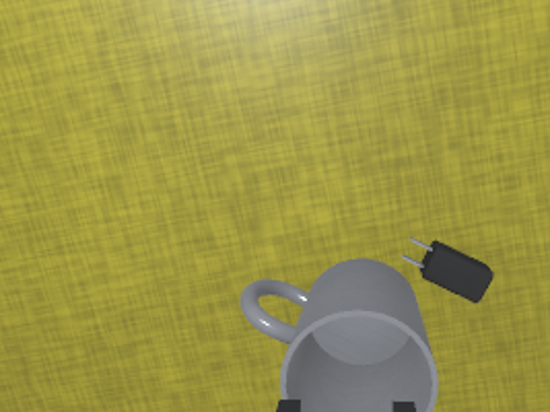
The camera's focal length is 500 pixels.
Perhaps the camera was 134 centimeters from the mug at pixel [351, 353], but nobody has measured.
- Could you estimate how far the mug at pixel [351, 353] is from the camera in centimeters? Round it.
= 35
